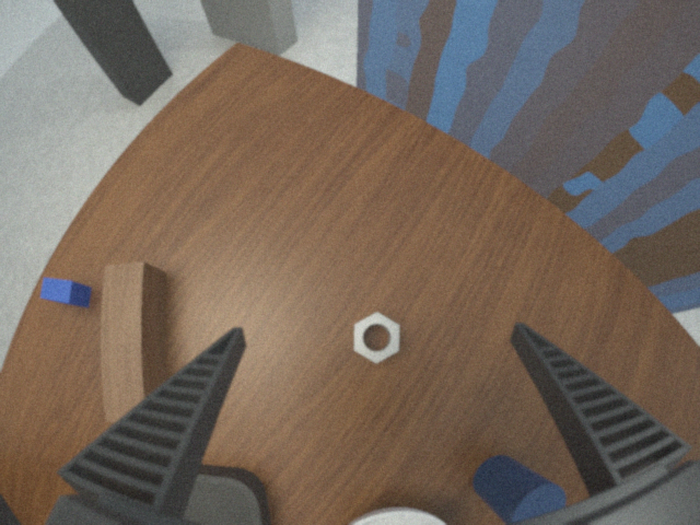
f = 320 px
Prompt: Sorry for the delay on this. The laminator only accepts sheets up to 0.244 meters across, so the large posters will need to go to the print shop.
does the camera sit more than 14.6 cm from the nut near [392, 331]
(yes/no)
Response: yes

